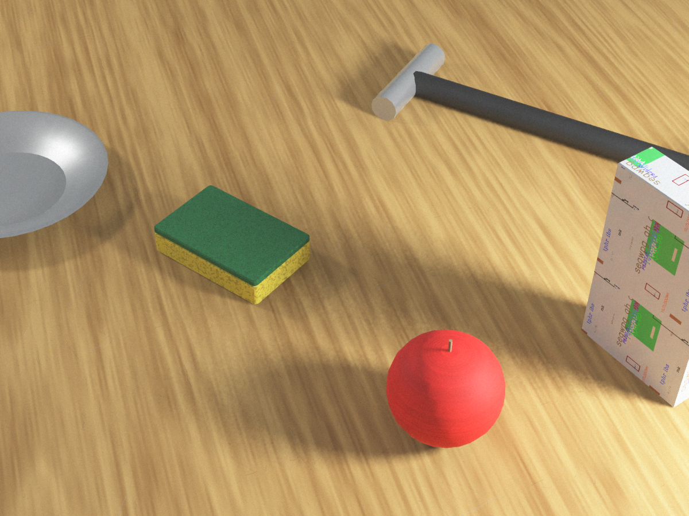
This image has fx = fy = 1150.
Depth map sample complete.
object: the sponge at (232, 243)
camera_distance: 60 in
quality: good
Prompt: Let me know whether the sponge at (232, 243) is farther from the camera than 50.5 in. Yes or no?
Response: yes

